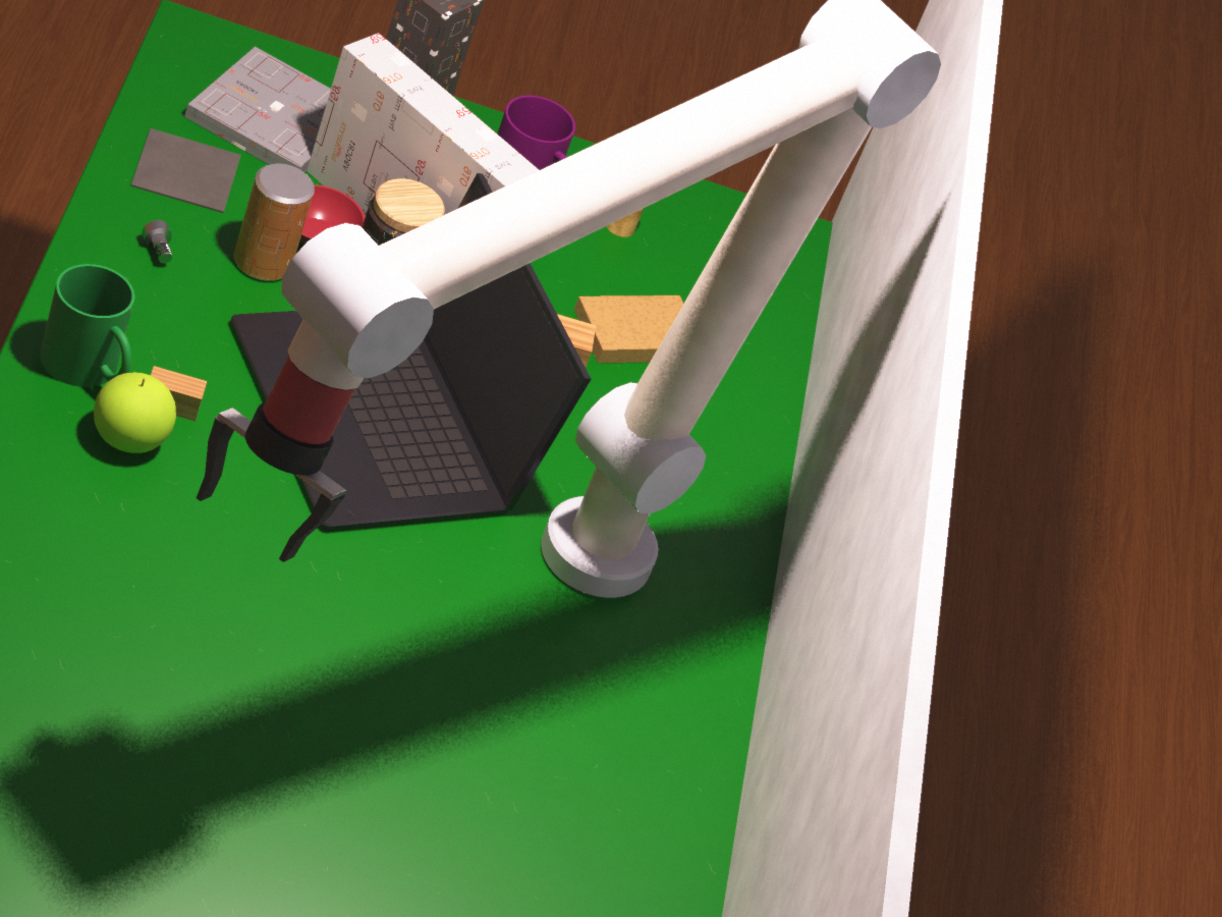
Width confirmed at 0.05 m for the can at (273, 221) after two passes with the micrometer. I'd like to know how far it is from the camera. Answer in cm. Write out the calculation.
Physical span = 5.0 cm (your figure)
Edges: (244, 214), (301, 230)
Apparent span = √((301 − 244)² + (230 − 214)²) = 59 px
Focal length ≈ 3260 px
Distance = focal length × physical span ÷ apparent span = 3260 × 5.0 ÷ 59 = 276.3 cm
